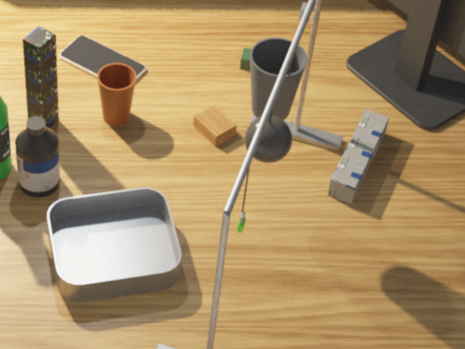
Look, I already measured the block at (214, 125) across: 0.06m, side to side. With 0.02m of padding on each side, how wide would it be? 0.1m
